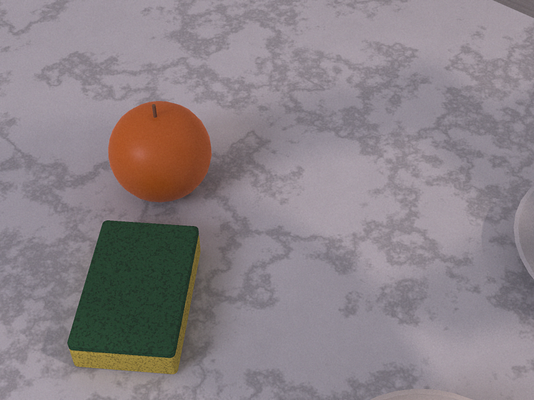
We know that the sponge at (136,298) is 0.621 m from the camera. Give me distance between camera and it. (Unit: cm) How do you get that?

Distance from the camera ≈ 62.1 cm (given)
So the depth is 62.1 cm.
